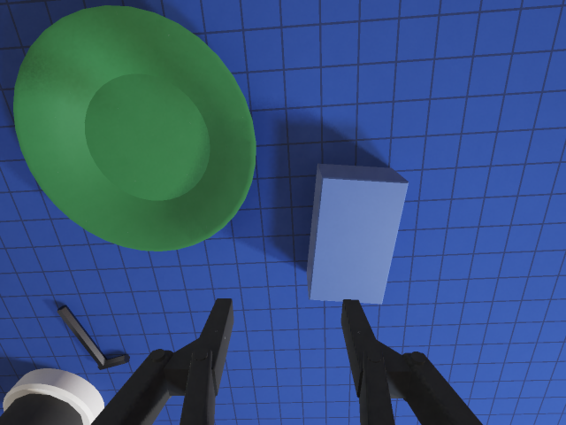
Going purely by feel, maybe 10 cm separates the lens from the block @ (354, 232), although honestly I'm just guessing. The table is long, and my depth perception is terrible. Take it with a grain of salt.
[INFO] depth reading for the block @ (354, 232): 20 cm.
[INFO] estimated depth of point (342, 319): 14 cm.
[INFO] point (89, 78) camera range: 20 cm.
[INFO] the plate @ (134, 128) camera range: 21 cm.
